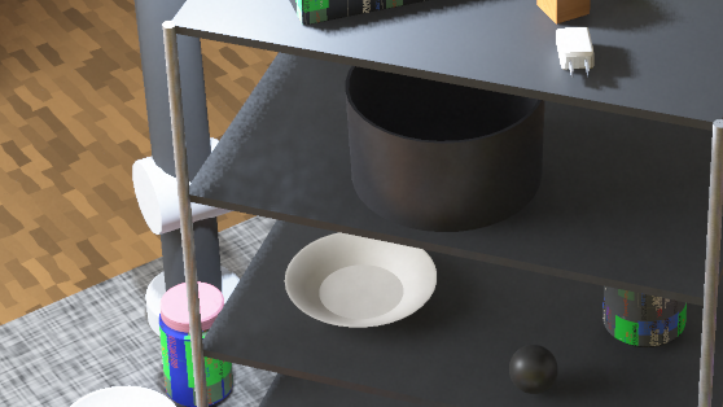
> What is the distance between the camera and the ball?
The camera is 226 centimetres from the ball.
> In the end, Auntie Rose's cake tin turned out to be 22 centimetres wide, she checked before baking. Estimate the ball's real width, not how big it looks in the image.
4 centimetres
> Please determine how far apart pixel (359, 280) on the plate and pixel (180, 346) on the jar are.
Around 21 centimetres.
